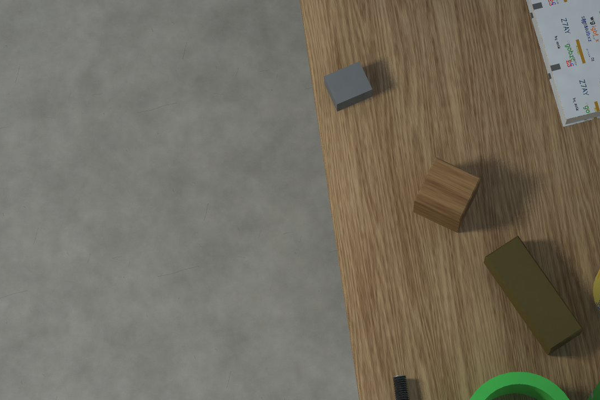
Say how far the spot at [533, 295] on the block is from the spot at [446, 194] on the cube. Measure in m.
0.11 m
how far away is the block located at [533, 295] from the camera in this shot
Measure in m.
1.8 m
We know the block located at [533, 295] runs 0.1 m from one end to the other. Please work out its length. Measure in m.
0.1 m
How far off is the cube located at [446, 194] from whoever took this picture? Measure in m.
1.81 m
